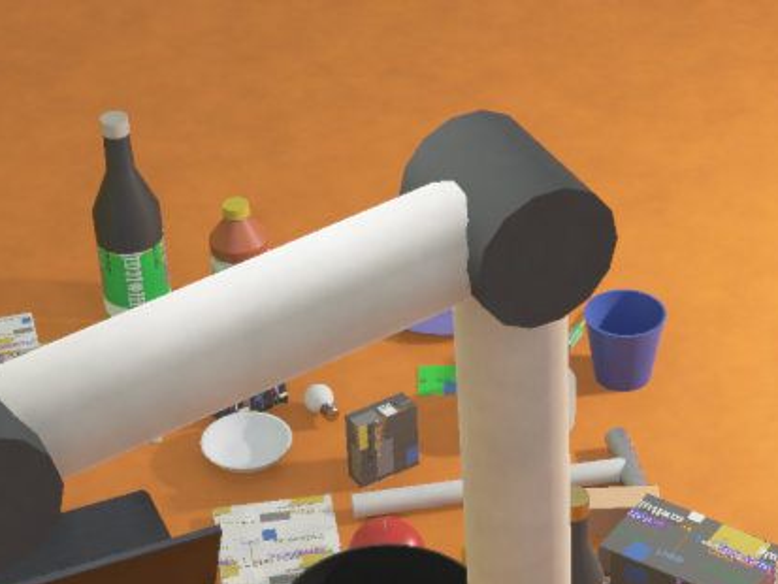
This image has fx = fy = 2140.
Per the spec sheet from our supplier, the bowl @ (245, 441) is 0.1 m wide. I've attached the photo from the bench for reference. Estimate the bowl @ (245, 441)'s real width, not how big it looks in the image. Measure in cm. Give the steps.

True size: about 10.0 cm (given)
So the width is 10.0 cm.
